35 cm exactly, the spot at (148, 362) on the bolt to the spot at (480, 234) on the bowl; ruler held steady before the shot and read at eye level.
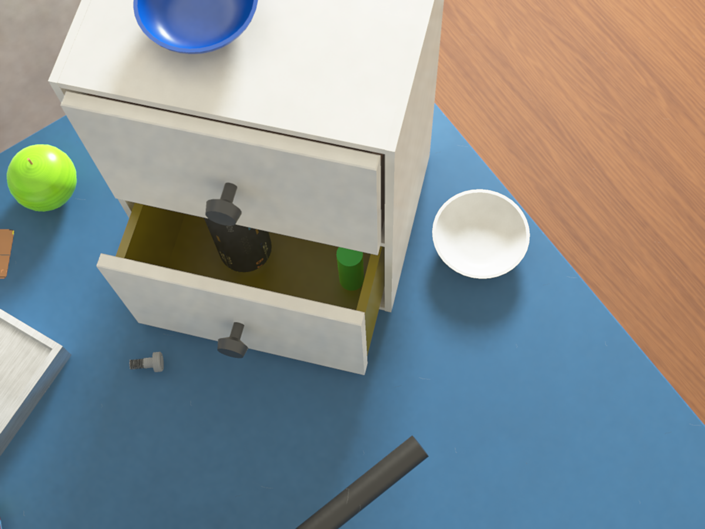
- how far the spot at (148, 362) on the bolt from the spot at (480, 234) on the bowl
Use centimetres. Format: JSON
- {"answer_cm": 35}
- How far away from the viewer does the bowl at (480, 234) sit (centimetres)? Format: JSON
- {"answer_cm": 98.4}
